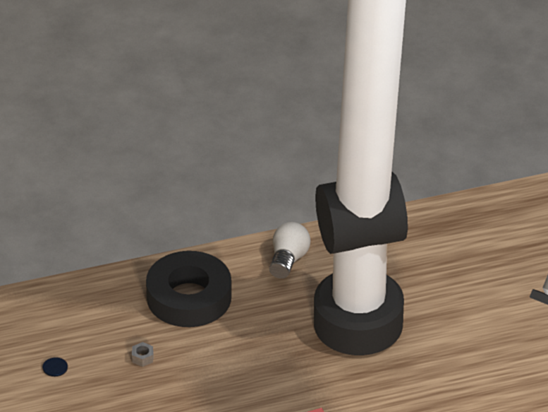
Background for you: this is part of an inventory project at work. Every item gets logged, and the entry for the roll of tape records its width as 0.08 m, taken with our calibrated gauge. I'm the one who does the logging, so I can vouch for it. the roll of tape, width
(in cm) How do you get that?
Physical size ≈ 8.0 cm (given)
No estimate is needed, so the answer is 8.0 cm.
